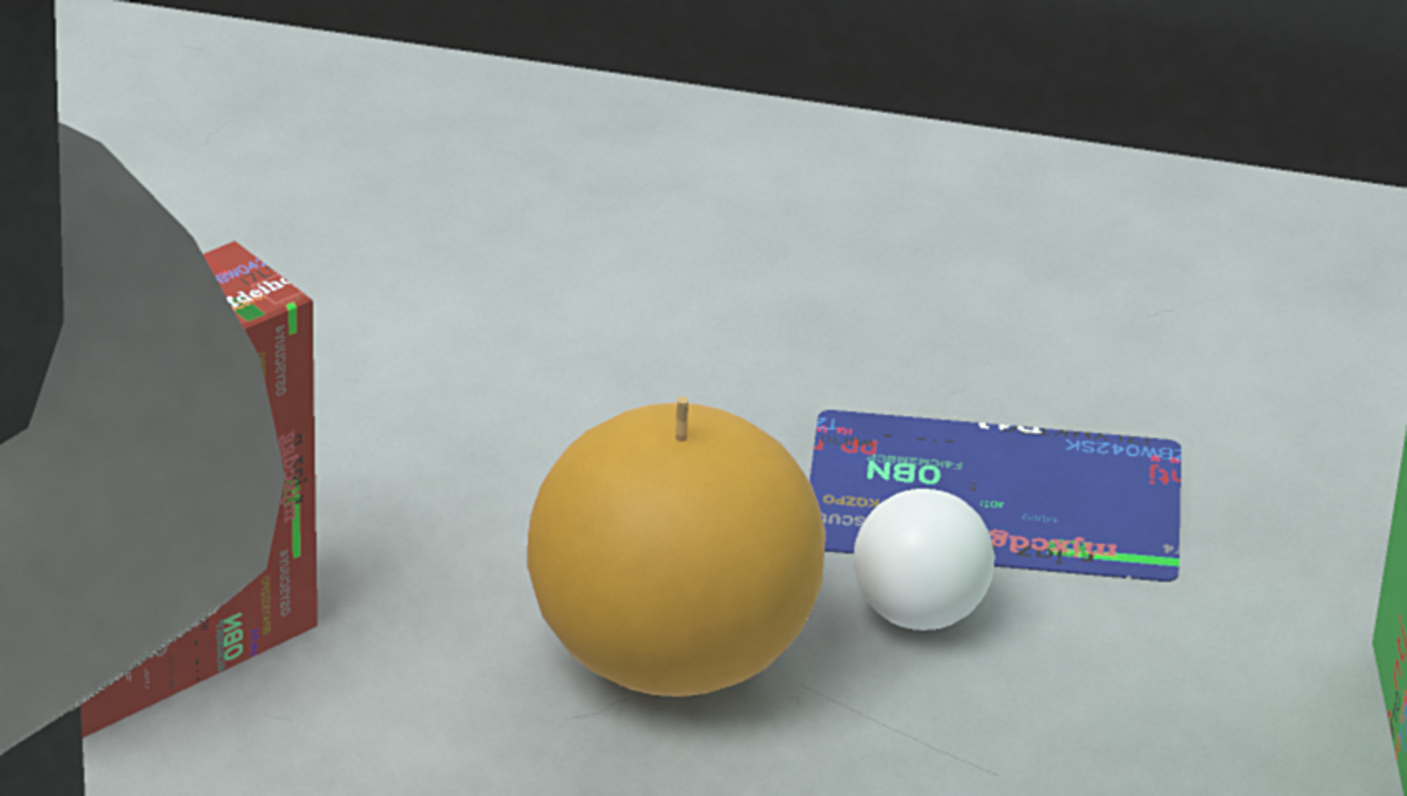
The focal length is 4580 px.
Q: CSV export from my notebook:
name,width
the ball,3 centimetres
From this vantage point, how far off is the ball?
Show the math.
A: Real size ≈ 3.0 cm (your figure)
Edges: (853, 559), (993, 559)
Size in the image = 993 - 853 = 140 px
Distance = focal length * real size / size in the image = 4580 * 3.0 / 140 = 98.1 cm
